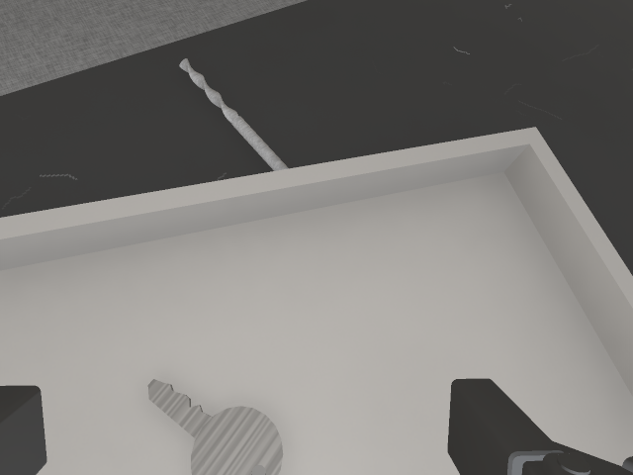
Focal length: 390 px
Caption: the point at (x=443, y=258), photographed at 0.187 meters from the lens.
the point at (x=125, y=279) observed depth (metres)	0.165
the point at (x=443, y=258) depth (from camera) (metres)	0.187
